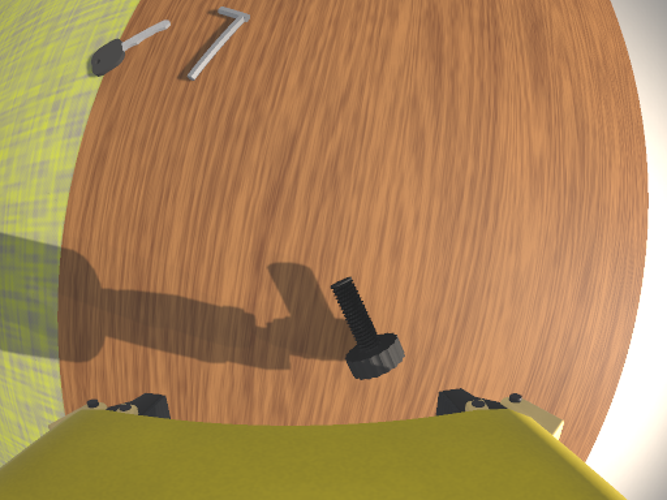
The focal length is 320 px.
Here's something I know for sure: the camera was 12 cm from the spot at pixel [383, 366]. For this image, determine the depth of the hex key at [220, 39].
around 13.8 cm
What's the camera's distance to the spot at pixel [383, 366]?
12 cm
